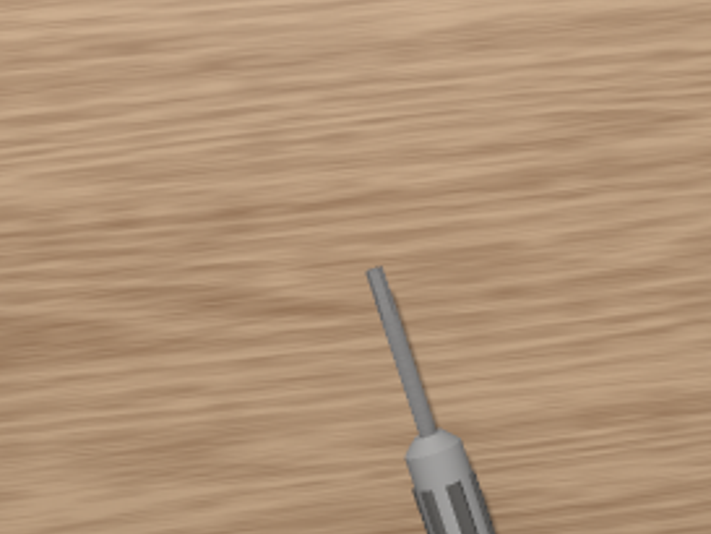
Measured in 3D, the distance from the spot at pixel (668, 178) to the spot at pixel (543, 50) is 4 cm.
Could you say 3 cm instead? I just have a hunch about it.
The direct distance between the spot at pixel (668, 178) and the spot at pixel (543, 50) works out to 4 cm.
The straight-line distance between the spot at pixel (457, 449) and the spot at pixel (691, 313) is 6 cm.
